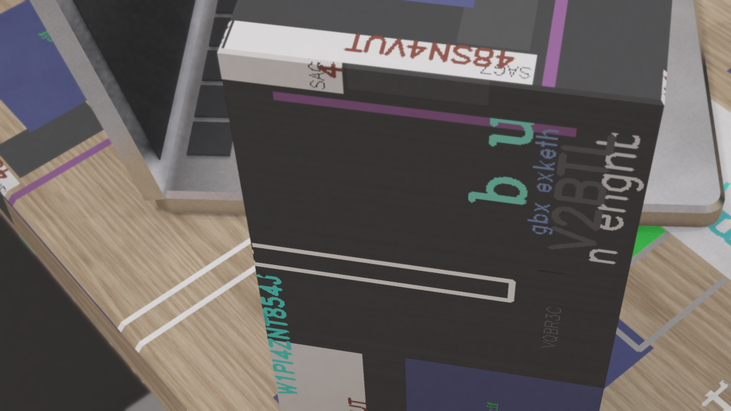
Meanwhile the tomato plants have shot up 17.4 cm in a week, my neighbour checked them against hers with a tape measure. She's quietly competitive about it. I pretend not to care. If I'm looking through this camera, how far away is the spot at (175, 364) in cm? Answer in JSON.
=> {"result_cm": 42.1}
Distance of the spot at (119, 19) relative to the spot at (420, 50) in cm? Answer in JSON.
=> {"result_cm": 18}
